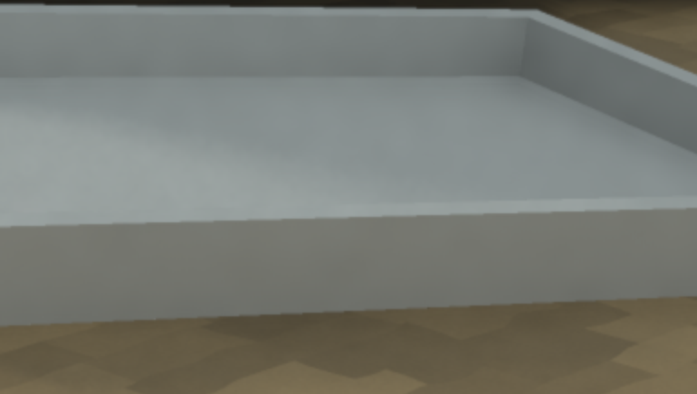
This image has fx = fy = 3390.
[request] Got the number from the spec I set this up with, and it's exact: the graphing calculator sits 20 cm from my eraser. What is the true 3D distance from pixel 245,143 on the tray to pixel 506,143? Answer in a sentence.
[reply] A string stretched from pixel 245,143 on the tray to pixel 506,143 would measure 6.3 cm.
